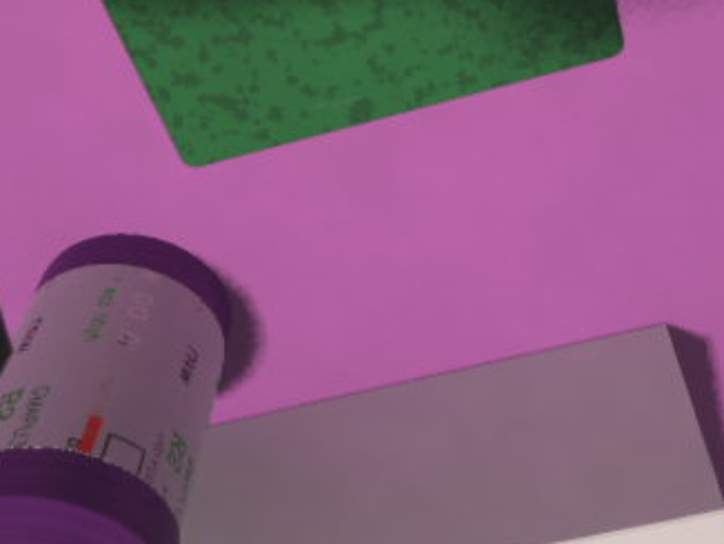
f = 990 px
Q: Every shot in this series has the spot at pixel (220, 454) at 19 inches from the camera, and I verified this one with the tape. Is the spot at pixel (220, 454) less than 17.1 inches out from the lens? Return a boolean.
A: false
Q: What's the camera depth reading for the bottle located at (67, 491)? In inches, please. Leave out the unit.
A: 12.9
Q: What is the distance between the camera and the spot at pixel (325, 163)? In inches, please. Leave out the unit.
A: 15.9
